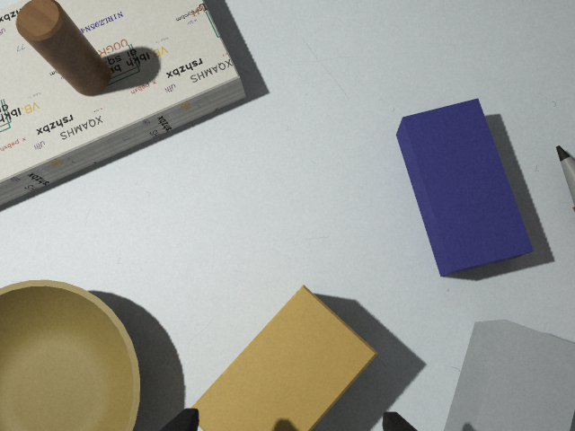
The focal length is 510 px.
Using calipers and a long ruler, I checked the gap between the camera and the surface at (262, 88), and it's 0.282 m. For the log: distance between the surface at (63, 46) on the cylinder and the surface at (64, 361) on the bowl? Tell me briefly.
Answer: 0.149 m
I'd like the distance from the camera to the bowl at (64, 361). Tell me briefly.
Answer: 0.25 m from the camera.
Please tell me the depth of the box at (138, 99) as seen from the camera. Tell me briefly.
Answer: It's 0.259 m away.
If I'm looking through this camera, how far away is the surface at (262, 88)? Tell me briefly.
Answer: I'll go with the given 0.282 m.
